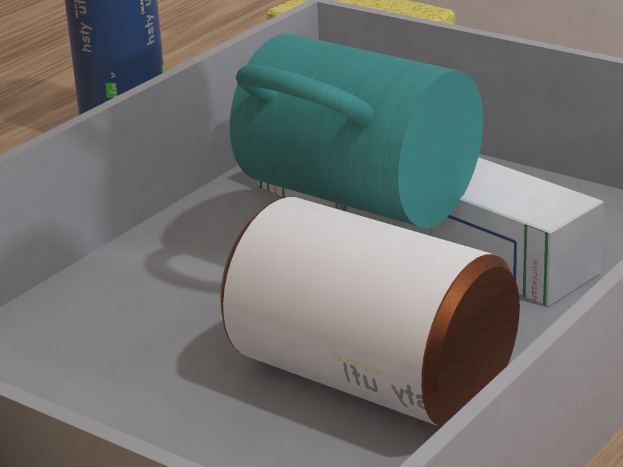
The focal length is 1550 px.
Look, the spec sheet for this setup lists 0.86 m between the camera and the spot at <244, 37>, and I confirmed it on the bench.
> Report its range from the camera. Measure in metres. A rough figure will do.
0.86
